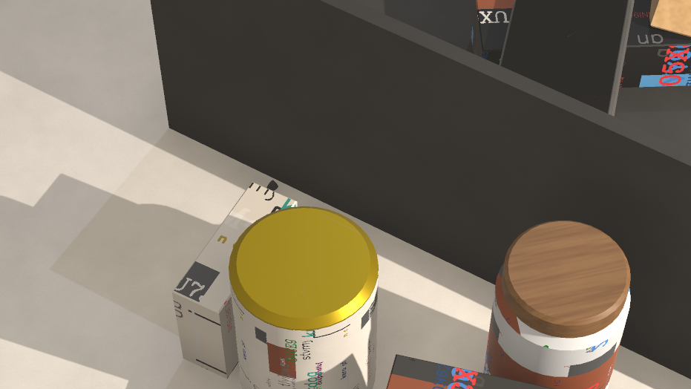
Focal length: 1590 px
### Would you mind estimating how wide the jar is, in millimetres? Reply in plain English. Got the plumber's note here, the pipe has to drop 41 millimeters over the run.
In reality, the jar is 64 millimeters wide.

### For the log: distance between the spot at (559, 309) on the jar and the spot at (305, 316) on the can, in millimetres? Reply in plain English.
The segment joining the spot at (559, 309) on the jar and the spot at (305, 316) on the can has a length of 123 millimeters.

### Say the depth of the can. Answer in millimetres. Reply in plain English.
The can sits 769 millimeters from the camera.

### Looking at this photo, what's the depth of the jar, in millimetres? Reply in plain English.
The range from the camera to the jar is 748 millimeters.

